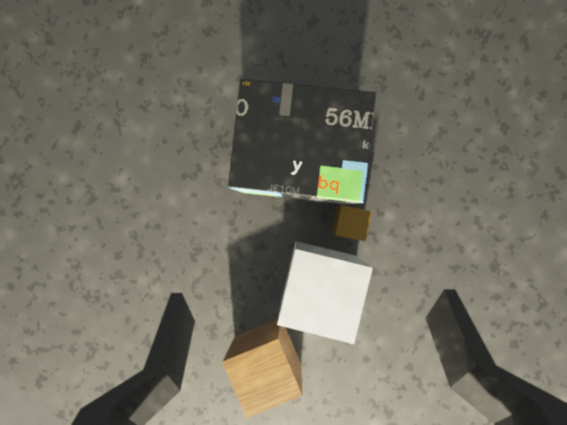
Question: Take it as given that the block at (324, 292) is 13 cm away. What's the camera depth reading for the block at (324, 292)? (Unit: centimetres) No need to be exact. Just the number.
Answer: 13

